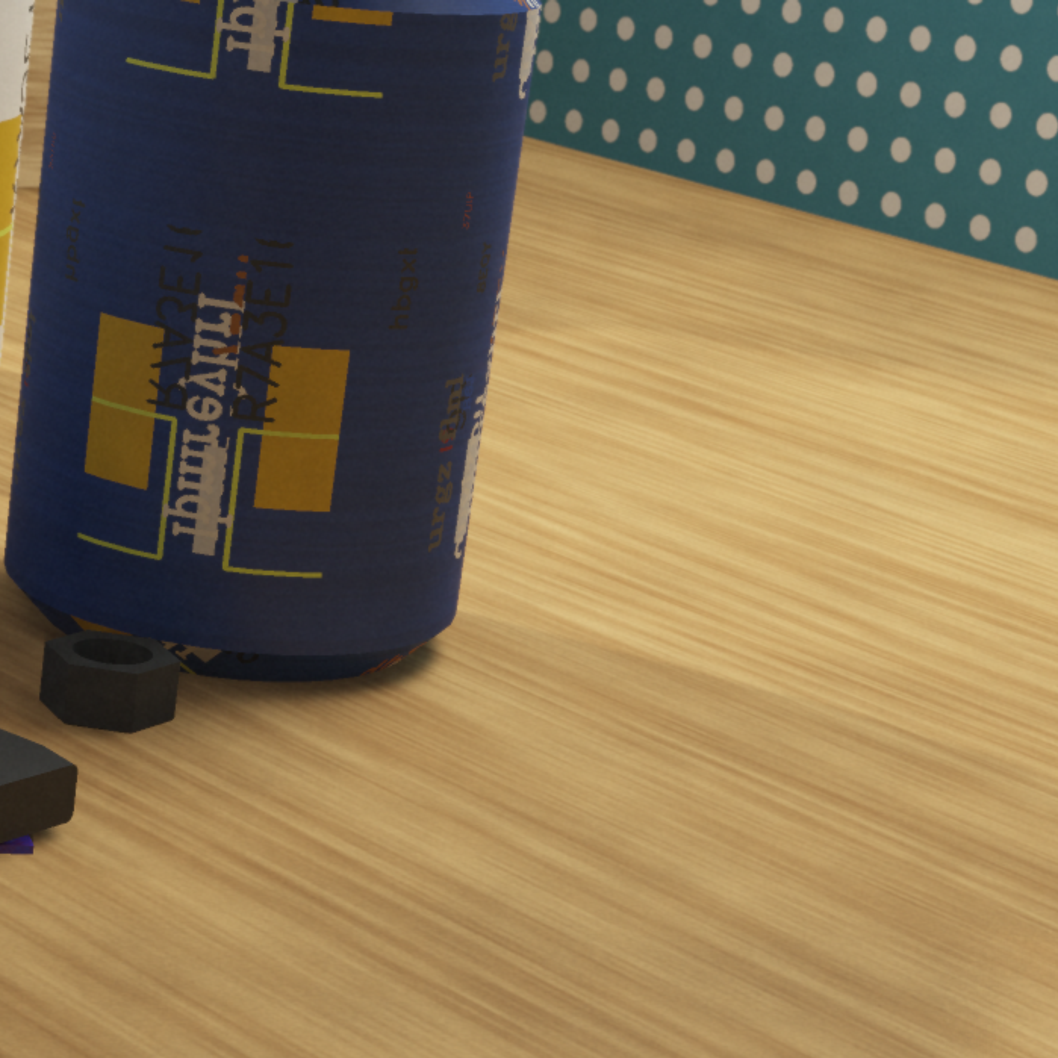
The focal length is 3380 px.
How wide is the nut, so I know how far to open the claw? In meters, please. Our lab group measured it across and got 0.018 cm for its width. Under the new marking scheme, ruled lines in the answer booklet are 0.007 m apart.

About 0.018 m, going by the photo. Is 0.018 cm a typo?

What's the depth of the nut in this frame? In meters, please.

0.445 m

